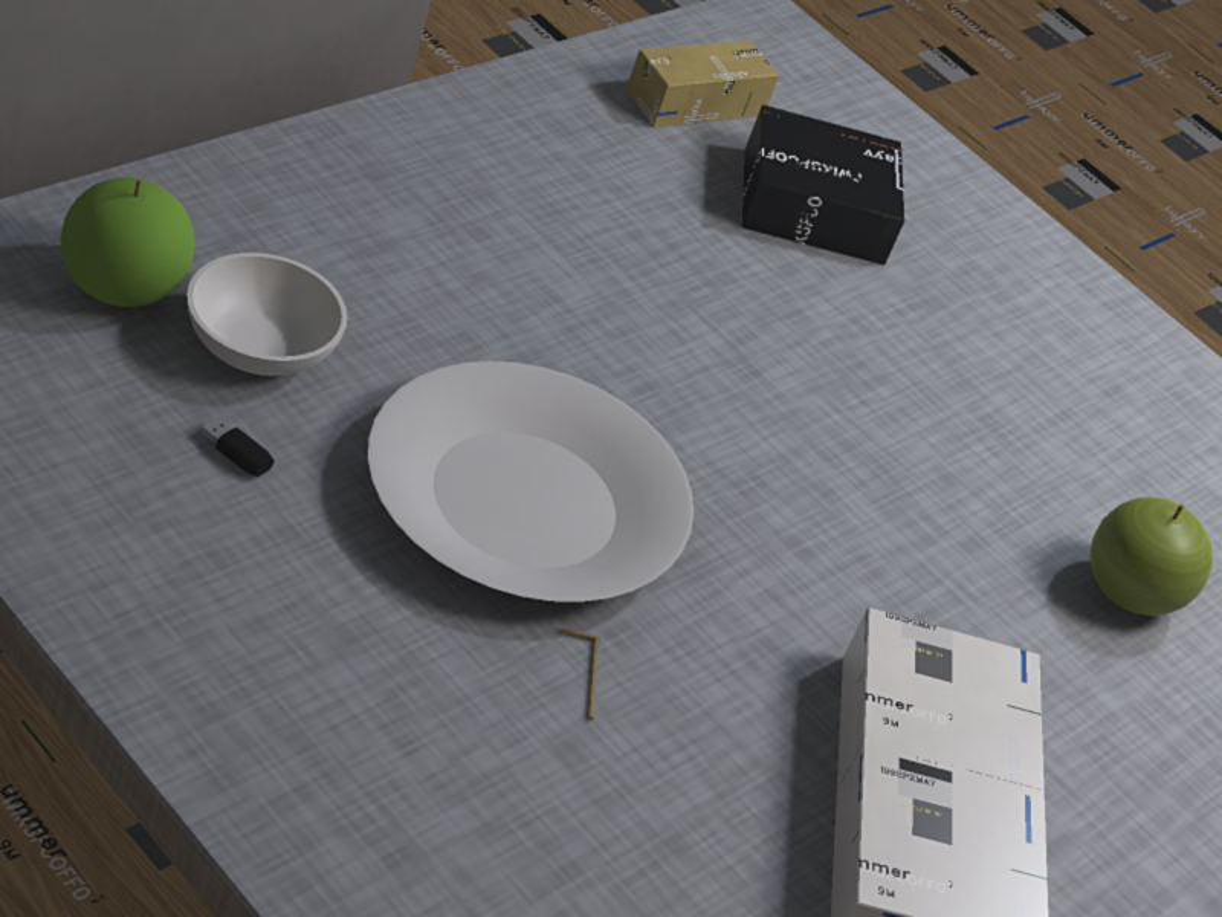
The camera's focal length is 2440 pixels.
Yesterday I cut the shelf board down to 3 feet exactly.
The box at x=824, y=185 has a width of 0.3 feet.
